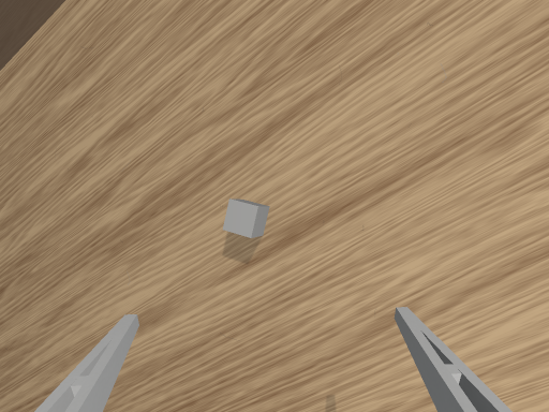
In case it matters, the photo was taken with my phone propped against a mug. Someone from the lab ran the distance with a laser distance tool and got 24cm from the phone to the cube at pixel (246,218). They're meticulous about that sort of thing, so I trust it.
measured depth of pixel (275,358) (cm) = 25.7
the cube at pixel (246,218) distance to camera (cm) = 24
